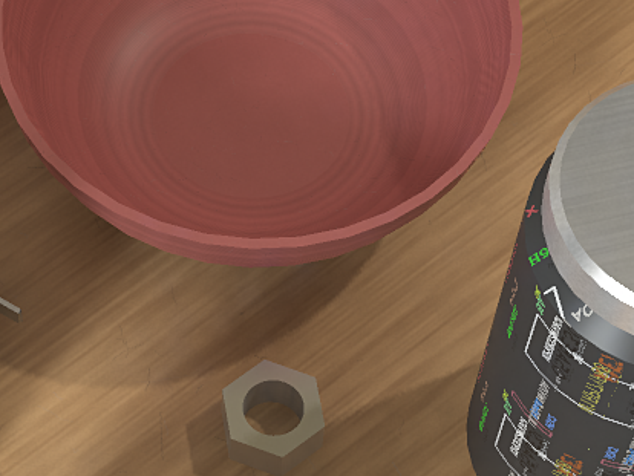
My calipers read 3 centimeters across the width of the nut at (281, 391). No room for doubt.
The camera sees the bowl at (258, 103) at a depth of 72 centimeters.
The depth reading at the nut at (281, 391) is 67 centimeters.
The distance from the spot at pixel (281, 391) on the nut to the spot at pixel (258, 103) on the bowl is 11 centimeters.
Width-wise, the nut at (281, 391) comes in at 3 centimeters.
